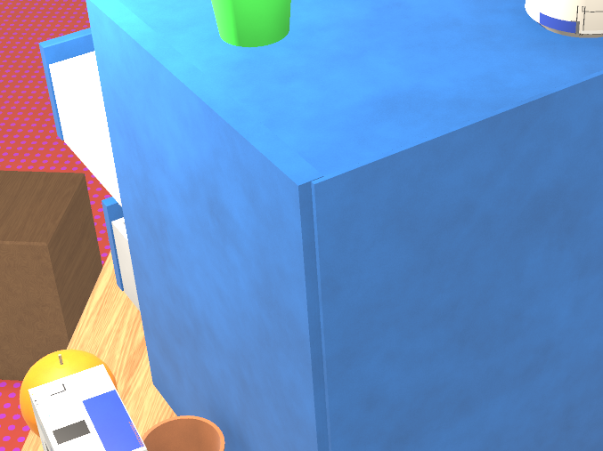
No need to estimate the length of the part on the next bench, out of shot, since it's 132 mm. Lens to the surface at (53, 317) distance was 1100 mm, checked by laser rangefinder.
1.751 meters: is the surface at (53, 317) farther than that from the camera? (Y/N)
N
